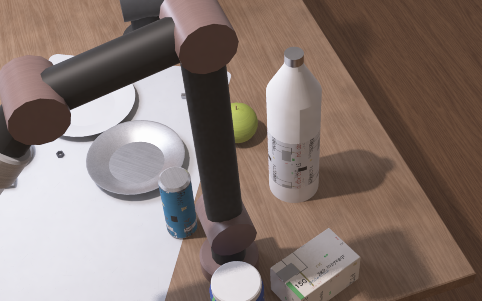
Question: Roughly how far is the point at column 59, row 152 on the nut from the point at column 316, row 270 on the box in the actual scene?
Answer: around 0.56 metres

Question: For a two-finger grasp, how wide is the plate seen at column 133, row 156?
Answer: around 0.18 metres

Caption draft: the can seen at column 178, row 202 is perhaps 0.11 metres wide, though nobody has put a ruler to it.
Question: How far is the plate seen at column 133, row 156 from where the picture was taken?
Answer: around 1.53 metres

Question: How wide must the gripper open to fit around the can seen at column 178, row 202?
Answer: around 0.05 metres

